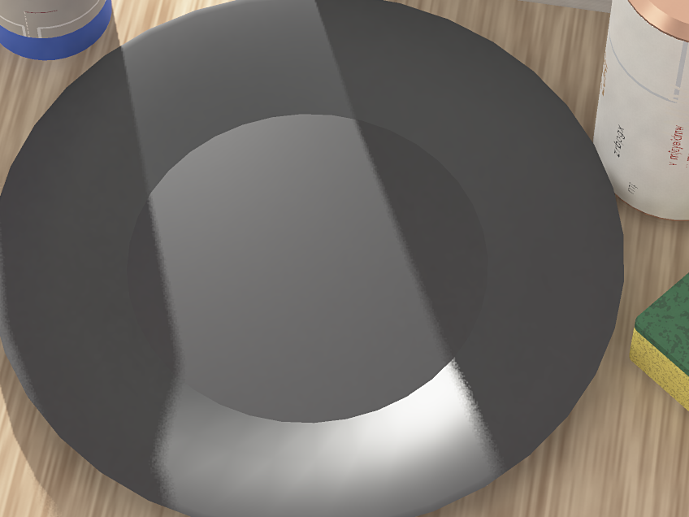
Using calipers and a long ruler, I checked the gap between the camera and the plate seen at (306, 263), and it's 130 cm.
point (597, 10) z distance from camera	138.8 cm
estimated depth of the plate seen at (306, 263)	130 cm
